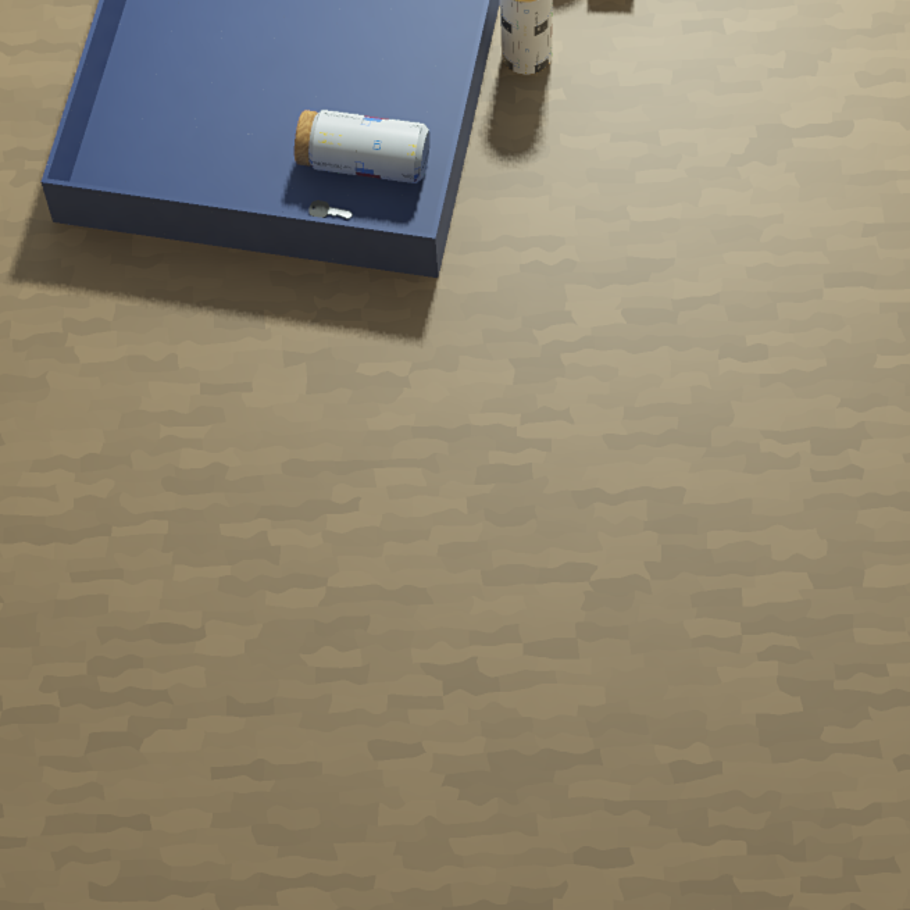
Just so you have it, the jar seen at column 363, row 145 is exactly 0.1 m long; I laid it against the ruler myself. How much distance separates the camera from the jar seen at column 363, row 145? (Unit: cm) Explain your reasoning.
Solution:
Actual size = 10.0 cm (from the question)
Opposite edges: (295, 136), (428, 154)
Size in pixels = sqrt((428 - 295)^2 + (154 - 136)^2) = 134 px
Focal length: about 2730 px
Distance from the camera = focal length * actual size / size in pixels = 2730 * 10.0 / 134 = 203.7 cm
